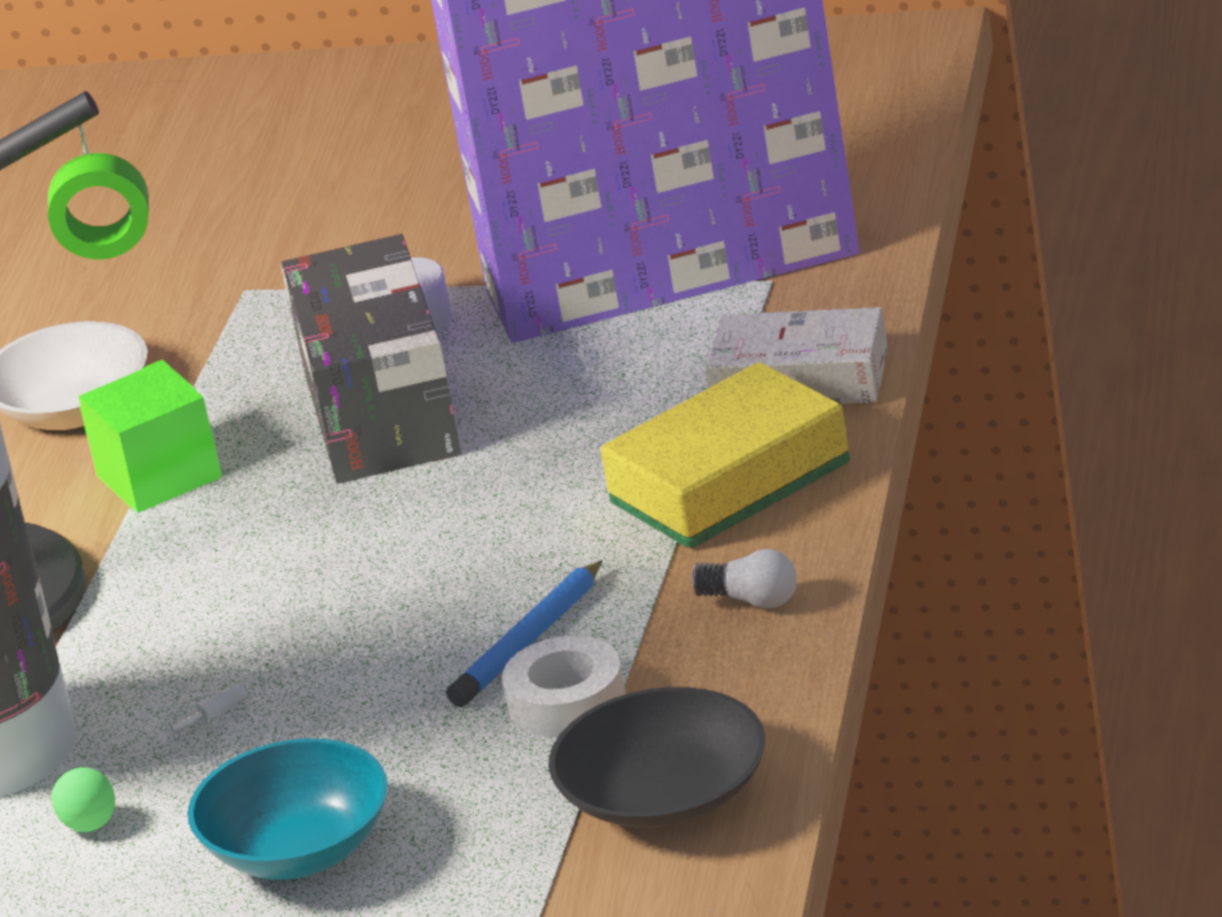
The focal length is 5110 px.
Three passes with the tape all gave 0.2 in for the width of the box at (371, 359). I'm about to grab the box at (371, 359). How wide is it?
About 0.2 ft, going by the photo. Is 0.2 in a typo?
